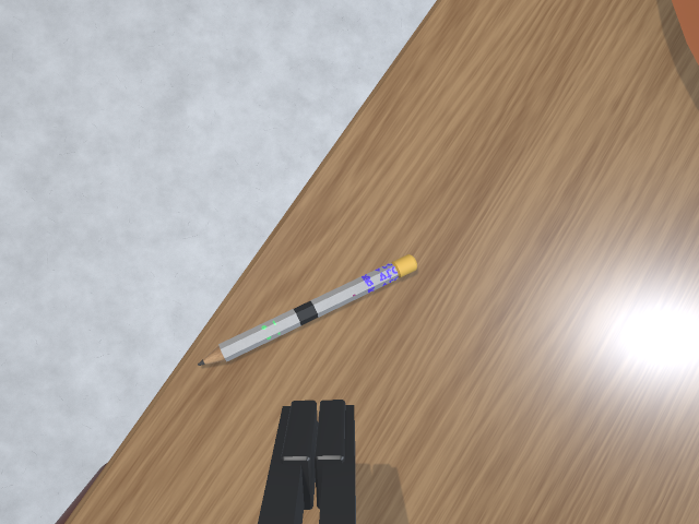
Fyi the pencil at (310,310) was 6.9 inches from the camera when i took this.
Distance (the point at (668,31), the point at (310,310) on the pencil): 7.5 inches
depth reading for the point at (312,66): 33.9 inches
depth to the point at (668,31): 8.7 inches
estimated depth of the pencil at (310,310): 6.9 inches
